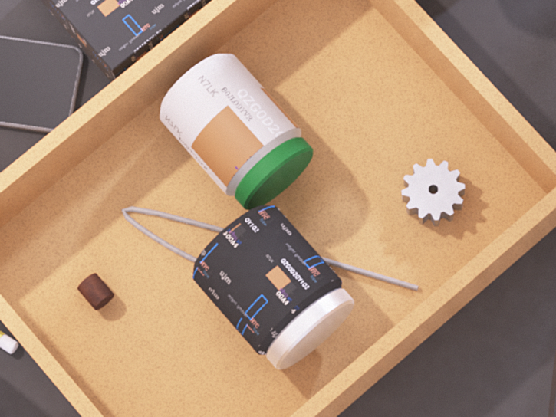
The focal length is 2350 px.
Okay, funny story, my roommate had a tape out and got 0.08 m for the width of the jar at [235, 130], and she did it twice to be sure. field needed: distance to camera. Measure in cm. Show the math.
True size = 8.0 cm (given)
Endpoints: (199, 163), (272, 98)
Size in pixels = sqrt((272 - 199)^2 + (163 - 98)^2) = 98 px
Distance from the camera = focal length * true size / size in pixels = 2350 * 8.0 / 98 = 191.8 cm
